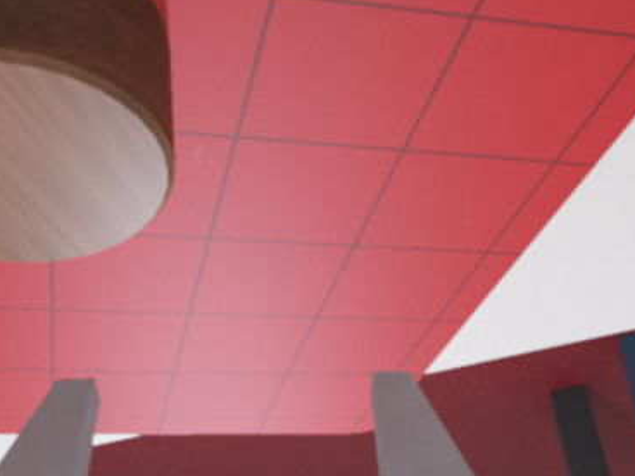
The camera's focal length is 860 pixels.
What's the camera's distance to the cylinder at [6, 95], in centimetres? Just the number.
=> 12.5
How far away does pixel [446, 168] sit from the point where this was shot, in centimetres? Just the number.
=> 20.1
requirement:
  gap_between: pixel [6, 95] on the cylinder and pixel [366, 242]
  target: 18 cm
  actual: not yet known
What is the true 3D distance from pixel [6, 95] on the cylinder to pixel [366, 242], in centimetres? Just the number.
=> 11.6
